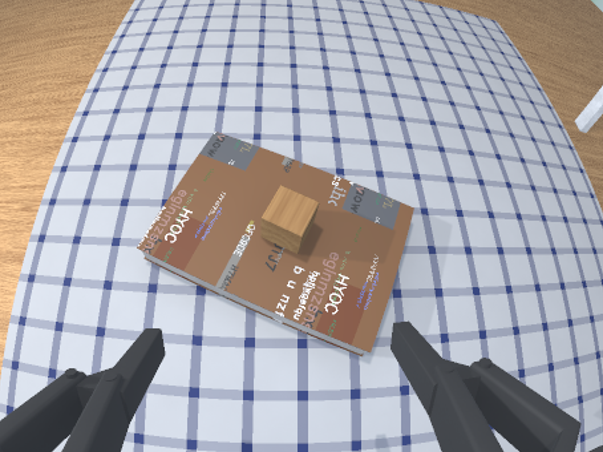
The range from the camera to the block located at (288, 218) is 31 centimetres.
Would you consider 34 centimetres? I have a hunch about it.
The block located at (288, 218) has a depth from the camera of 31 centimetres.
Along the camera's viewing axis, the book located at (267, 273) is 32 centimetres out.
